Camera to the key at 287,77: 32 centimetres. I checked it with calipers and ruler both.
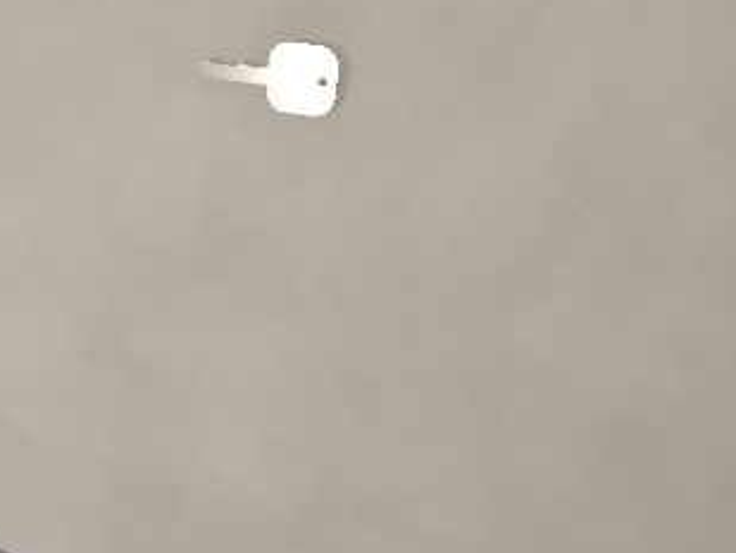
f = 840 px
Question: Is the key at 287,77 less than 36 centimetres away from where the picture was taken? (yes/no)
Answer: Yes.

